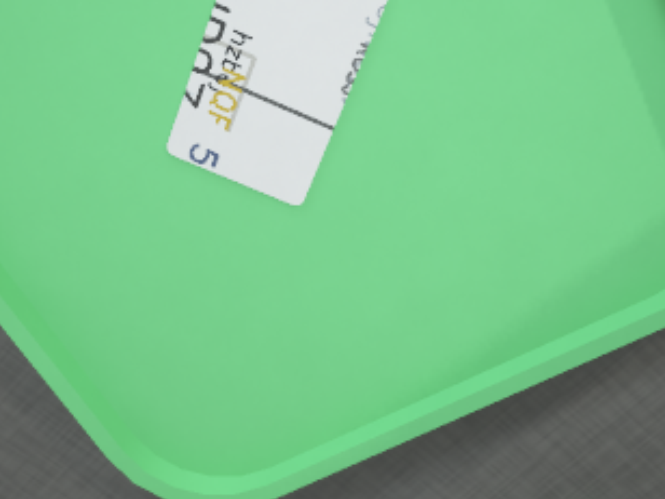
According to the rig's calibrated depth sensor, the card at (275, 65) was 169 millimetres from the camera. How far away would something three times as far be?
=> It works out to 507 millimetres.
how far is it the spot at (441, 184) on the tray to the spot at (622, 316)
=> Measured in 3D, the distance from the spot at (441, 184) on the tray to the spot at (622, 316) is 68 millimetres.
